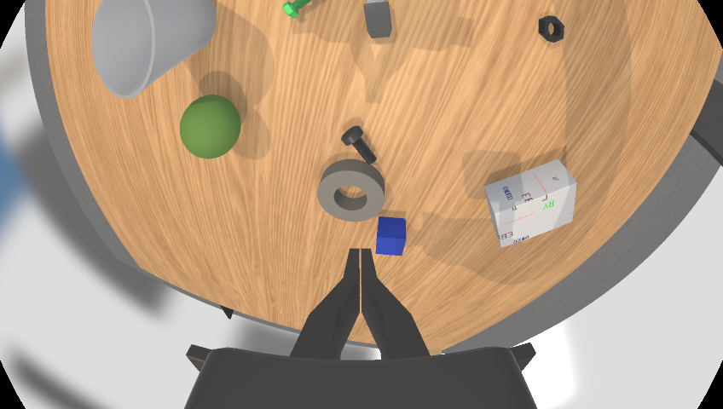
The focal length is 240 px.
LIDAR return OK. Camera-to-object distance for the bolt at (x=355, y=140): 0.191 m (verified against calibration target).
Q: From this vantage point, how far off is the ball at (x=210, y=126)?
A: The camera is 0.156 m from the ball at (x=210, y=126).
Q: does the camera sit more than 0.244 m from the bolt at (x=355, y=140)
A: no
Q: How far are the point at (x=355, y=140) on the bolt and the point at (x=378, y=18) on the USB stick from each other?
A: I get 0.096 m.
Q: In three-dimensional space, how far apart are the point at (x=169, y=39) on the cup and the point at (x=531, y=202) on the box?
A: I get 0.304 m.
